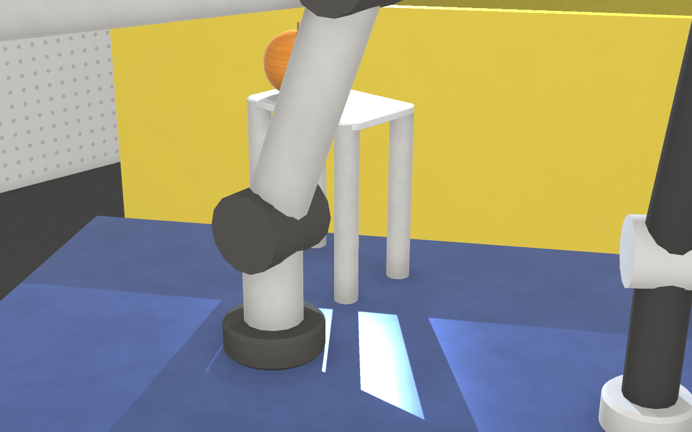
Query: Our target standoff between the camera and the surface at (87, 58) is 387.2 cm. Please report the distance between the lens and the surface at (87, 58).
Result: The depth is 386.2 cm.
